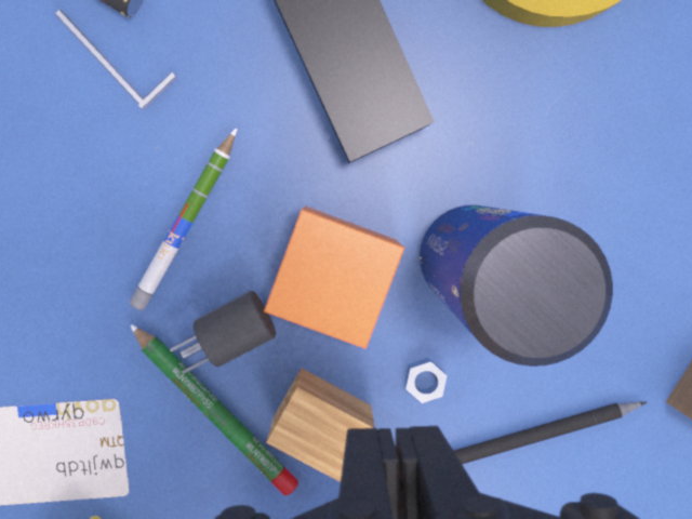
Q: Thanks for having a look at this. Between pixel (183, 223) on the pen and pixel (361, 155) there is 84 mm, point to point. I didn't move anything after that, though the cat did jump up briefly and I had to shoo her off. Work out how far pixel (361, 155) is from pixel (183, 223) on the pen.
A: 84 mm.
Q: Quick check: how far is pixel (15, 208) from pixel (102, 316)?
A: 60 mm.
